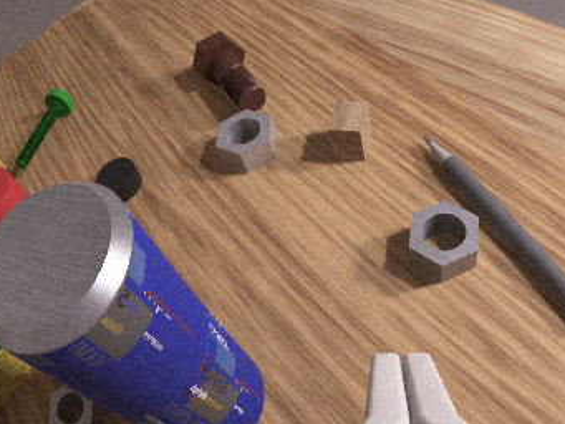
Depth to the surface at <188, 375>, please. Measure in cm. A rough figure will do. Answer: Approximately 16 cm
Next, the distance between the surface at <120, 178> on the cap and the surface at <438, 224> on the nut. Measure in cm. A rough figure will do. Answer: Approximately 19 cm
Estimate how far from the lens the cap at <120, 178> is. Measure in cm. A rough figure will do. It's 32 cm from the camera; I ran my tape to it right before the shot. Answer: 32 cm
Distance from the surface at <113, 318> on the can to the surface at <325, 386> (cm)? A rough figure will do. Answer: Approximately 13 cm
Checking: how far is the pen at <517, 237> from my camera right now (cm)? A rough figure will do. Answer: Approximately 24 cm
